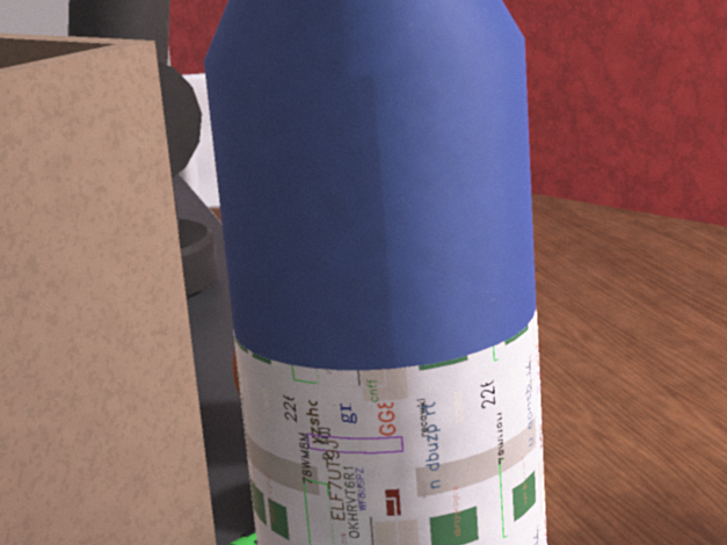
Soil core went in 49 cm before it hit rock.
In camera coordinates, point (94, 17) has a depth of 88 cm.
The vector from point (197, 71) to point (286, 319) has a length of 551.7 cm.
